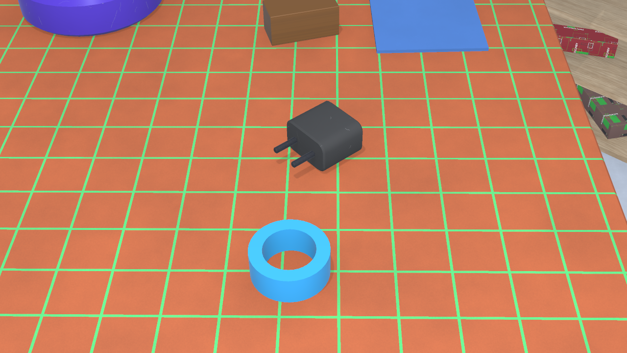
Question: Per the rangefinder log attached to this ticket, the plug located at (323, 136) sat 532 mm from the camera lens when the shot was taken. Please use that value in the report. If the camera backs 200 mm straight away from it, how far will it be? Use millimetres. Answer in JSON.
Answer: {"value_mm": 732}

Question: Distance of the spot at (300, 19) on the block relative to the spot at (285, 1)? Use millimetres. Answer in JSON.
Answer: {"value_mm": 22}

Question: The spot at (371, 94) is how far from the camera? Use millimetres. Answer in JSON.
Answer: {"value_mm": 607}

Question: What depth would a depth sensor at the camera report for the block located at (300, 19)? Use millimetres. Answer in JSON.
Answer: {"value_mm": 648}

